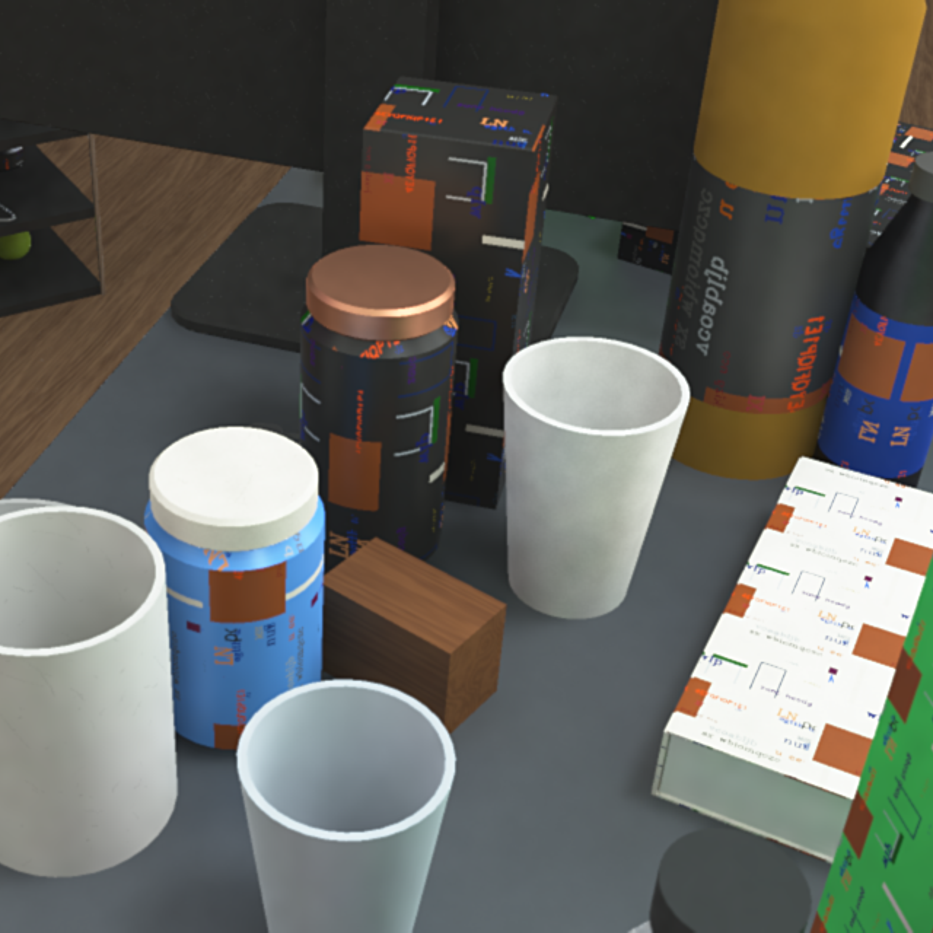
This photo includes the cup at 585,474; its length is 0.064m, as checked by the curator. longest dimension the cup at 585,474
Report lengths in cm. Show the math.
Physical size = 6.4 cm, as given
There's nothing to calculate: the length is 6.4 cm.
